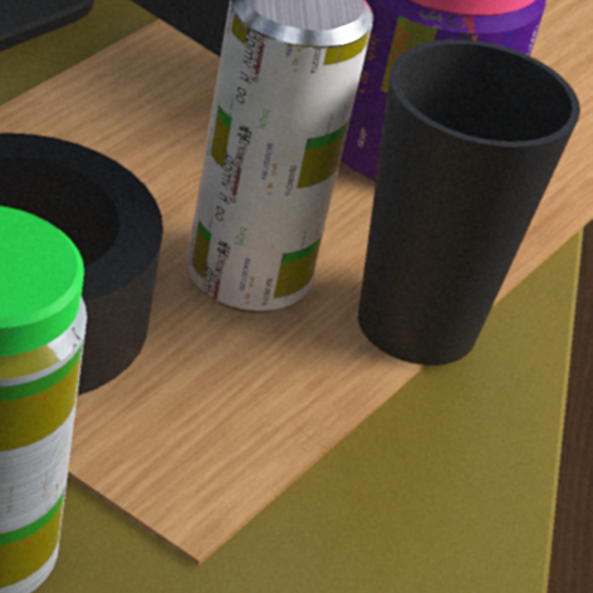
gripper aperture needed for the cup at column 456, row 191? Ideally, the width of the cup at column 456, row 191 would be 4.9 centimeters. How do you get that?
Distance from the camera ≈ 65.6 cm
Opposite edges: (377, 167), (524, 235)
Size in the image = √((524 − 377)² + (235 − 167)²) = 162 px
Focal length ≈ 1730 px
Physical size = distance from the camera × size in the image ÷ focal length = 65.6 × 162 ÷ 1730 = 6.1 cm
